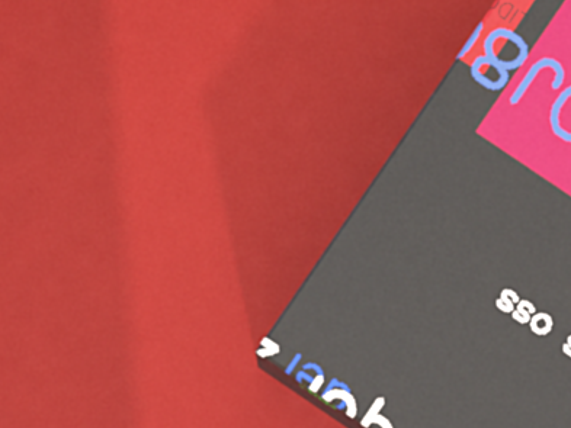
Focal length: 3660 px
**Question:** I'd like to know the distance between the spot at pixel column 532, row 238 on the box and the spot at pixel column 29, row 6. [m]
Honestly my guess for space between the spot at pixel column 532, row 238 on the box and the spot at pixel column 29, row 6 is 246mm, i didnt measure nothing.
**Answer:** 0.15 meters.

